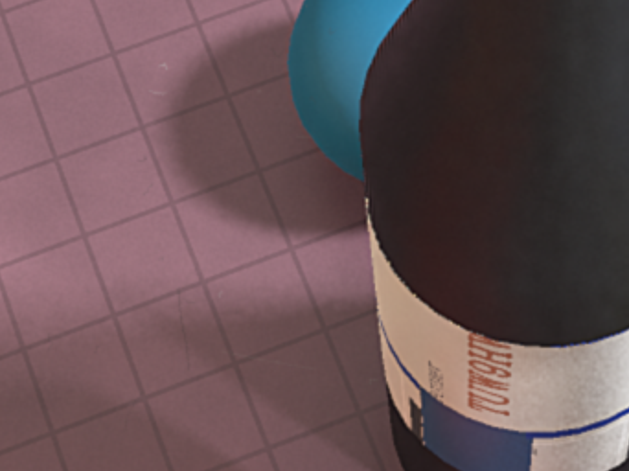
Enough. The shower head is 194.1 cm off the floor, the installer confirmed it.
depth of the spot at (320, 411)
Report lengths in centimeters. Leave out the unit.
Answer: 45
